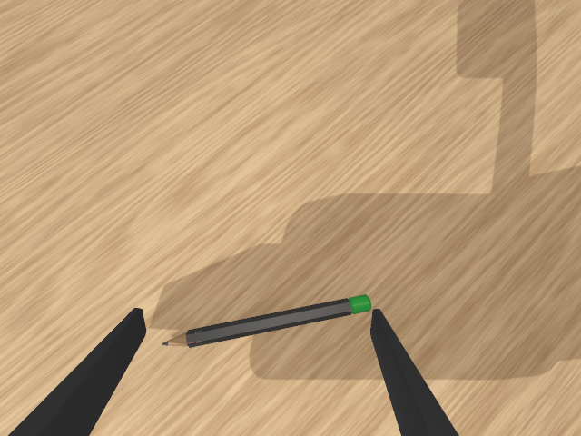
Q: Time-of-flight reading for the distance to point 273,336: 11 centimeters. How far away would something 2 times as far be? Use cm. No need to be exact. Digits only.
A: 22
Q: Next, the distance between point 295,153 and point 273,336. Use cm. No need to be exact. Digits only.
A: 7
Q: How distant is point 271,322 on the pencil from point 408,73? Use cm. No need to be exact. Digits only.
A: 12
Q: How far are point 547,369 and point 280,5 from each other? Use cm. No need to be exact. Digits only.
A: 18
